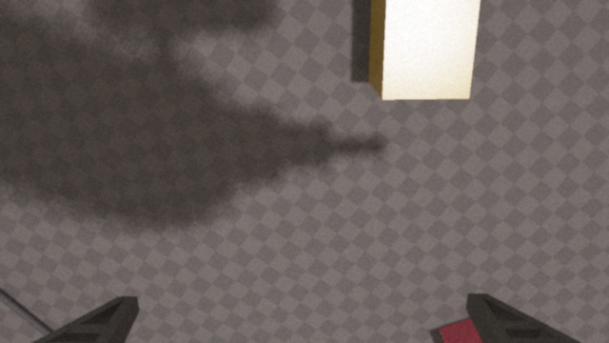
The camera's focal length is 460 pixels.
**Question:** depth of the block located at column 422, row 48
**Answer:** It's roughly 164 mm from the lens.

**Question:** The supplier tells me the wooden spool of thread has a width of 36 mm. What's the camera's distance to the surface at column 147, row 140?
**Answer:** 218 mm, roughly.

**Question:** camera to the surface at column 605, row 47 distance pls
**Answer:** The depth is 202 mm.

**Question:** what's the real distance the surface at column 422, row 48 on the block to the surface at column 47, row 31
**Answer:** roughly 161 mm

